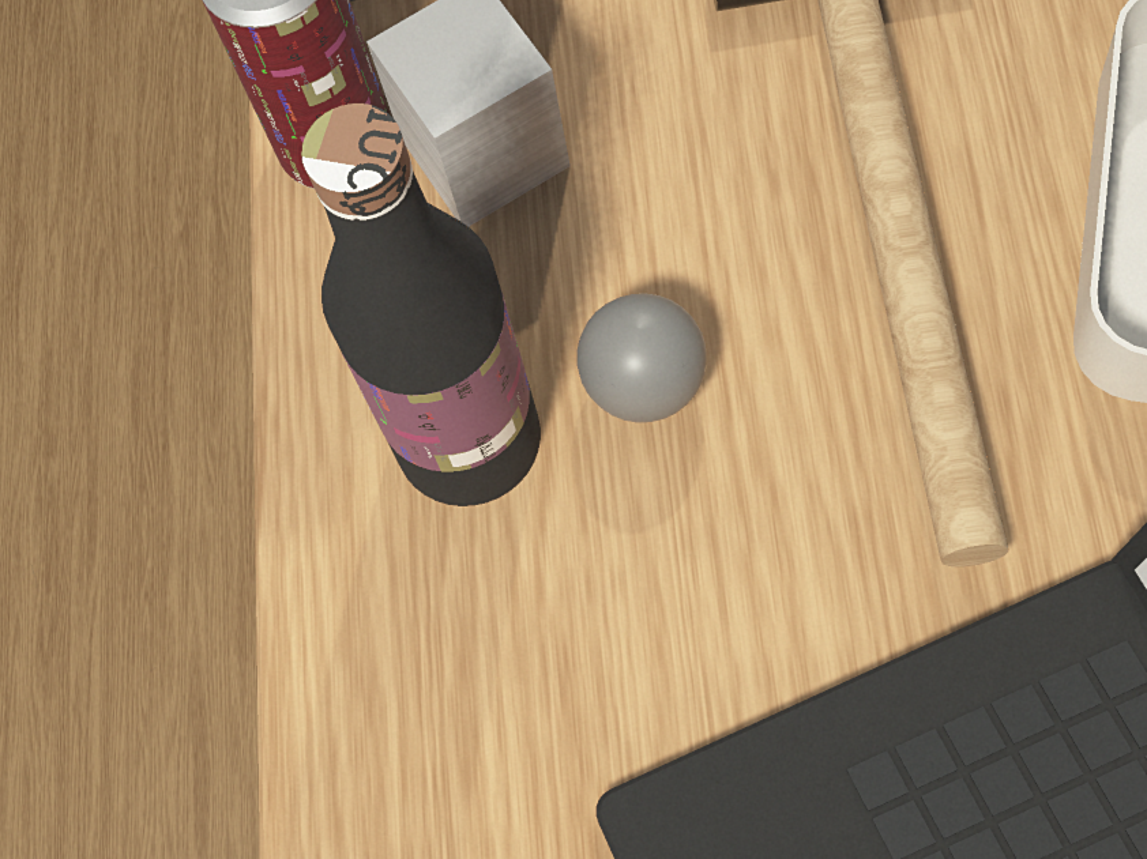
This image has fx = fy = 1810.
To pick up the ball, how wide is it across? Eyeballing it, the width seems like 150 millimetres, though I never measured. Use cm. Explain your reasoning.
Distance from the camera ≈ 69.8 cm
Opposite edges: (596, 402), (687, 312)
Size in the image = √((687 - 596)² + (402 - 312)²) = 128 px
True size = distance from the camera × size in the image / focal length = 69.8 × 128 / 1810 = 4.9 cm
